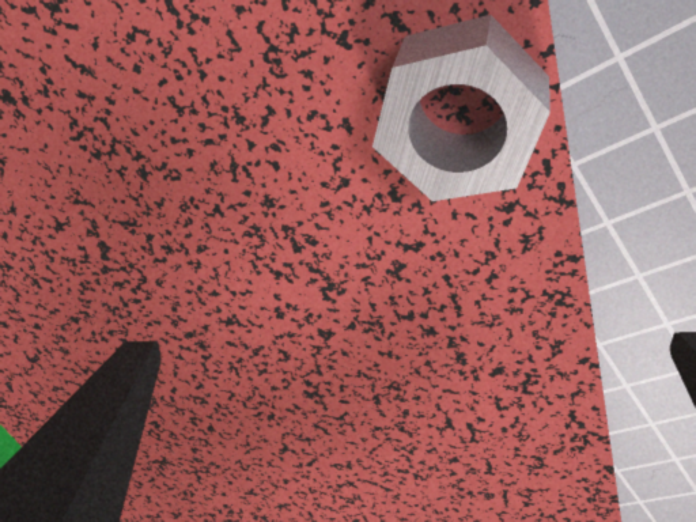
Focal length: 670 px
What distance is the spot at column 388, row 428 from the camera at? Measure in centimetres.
The depth is 28 cm.

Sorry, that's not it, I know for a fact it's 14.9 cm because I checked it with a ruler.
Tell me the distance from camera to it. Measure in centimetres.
The camera is 14.9 cm from the spot at column 388, row 428.

